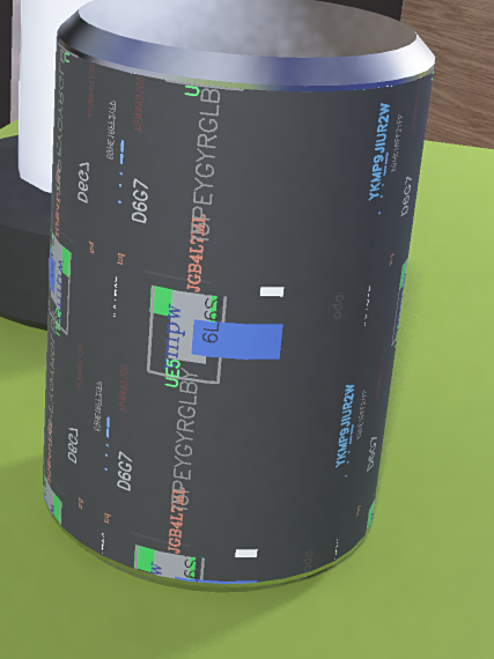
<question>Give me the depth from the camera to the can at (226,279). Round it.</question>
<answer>23 cm.</answer>
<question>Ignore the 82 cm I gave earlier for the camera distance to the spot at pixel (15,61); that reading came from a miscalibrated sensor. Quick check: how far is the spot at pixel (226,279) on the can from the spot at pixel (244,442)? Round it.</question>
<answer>3 cm.</answer>
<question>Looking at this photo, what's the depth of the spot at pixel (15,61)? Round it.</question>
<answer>255 cm.</answer>
